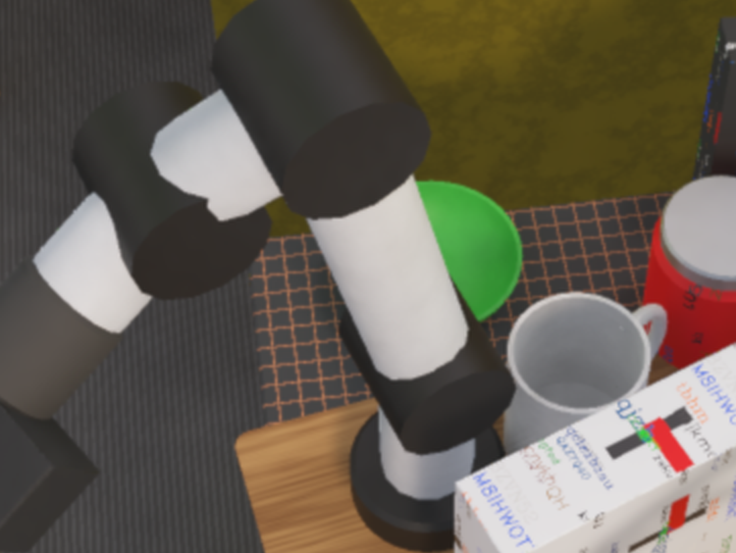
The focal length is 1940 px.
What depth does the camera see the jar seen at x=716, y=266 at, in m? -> Maybe 1.182 metres.
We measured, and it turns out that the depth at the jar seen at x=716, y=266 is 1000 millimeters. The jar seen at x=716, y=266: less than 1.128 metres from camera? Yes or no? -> yes
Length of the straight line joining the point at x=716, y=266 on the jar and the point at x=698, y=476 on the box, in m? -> 0.169 metres
